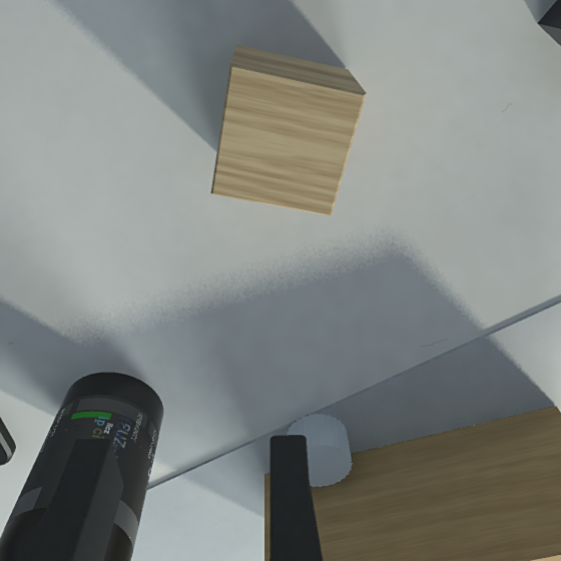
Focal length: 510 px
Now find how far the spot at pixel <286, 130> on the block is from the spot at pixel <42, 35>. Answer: 8.8 centimeters
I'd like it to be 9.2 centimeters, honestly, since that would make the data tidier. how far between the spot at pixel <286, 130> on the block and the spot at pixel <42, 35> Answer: 8.8 centimeters
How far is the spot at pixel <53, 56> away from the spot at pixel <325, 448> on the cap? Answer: 19.4 centimeters
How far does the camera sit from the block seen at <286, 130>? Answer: 14.6 centimeters
